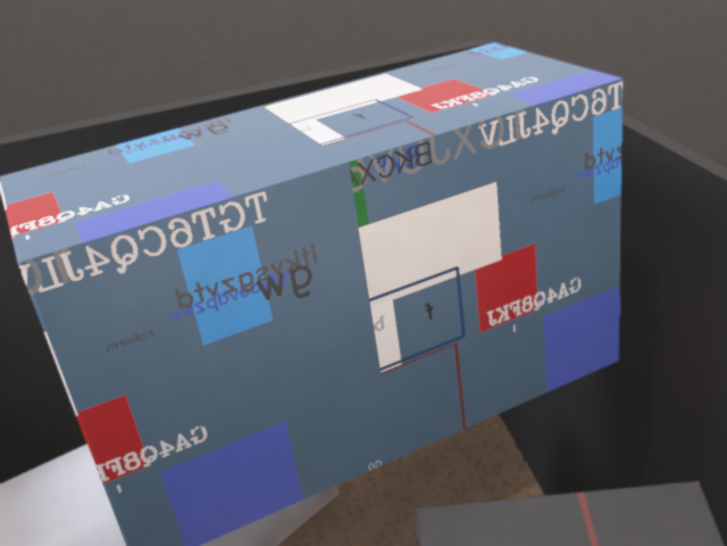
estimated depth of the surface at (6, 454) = 377 mm.
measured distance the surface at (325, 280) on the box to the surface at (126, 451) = 66 mm.
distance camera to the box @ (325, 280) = 215 mm.
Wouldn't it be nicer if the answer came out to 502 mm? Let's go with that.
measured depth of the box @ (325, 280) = 215 mm.
